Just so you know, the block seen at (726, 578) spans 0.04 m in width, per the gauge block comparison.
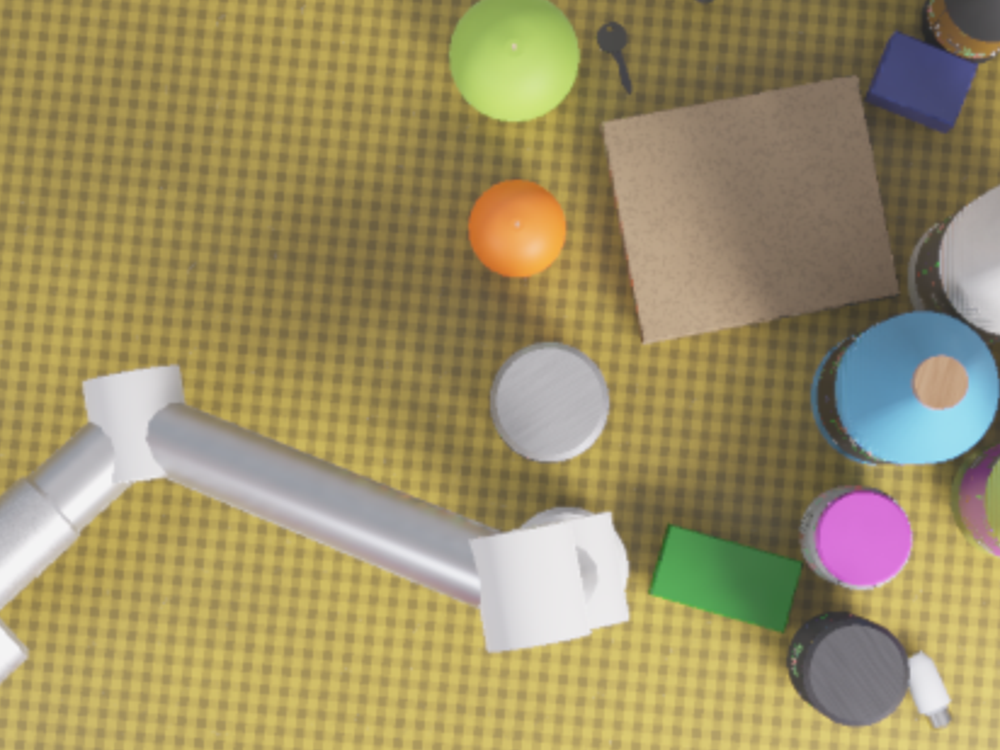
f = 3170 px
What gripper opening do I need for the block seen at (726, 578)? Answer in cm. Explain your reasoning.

Actual size ≈ 4.0 cm (as stated)
No estimate is needed, so the answer is 4.0 cm.
